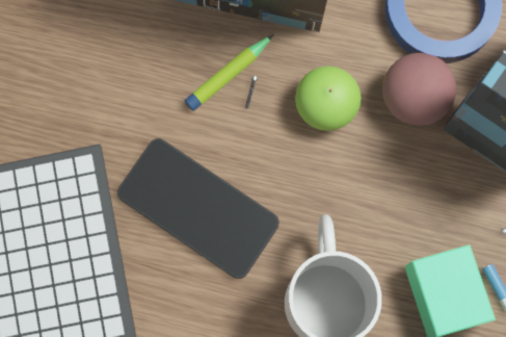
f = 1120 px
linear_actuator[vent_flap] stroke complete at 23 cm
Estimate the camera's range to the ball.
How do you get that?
Real span: about 6.4 cm
Edges: (393, 63), (444, 114)
Apparent span = sqrt((444 - 393)^2 + (114 - 63)^2) = 72 px
Depth = focal length * real span / apparent span = 1120 * 6.4 / 72 = 99.6 cm
